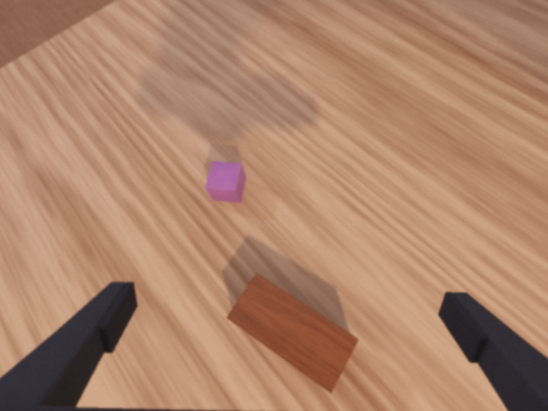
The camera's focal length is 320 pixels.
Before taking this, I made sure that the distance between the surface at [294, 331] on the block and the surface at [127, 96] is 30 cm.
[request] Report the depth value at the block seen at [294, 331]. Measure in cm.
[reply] 20.4
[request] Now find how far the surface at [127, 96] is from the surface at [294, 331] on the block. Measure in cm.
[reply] 30
